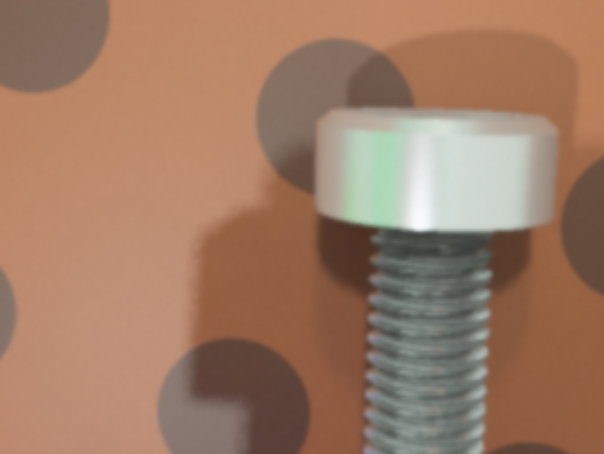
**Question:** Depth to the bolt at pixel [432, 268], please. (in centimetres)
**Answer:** 15 cm

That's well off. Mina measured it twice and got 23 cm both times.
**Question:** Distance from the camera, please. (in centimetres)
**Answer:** 23 cm

